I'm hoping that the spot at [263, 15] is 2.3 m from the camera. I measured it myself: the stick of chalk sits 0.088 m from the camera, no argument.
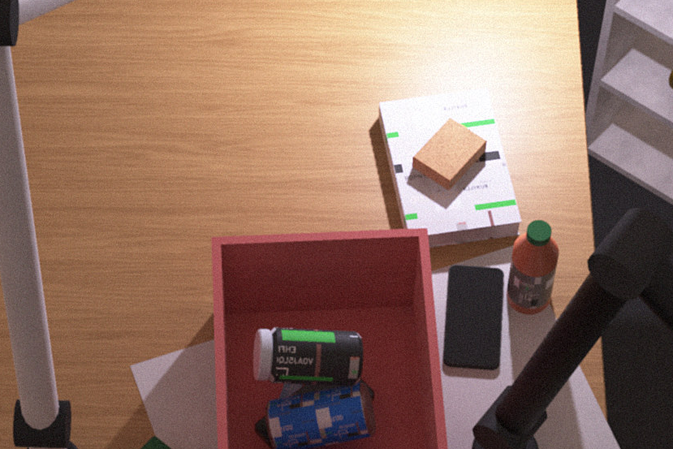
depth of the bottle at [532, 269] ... 2.68 m.
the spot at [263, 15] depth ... 3.03 m.
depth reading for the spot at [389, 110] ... 2.9 m.
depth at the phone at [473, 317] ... 2.76 m.
